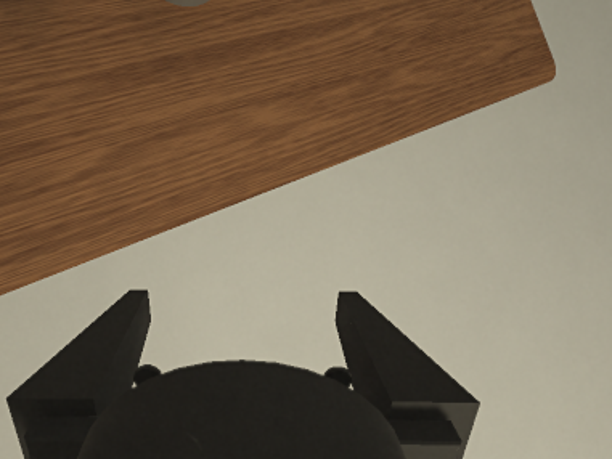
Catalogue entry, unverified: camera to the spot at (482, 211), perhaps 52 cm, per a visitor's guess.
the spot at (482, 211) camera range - 37.5 cm
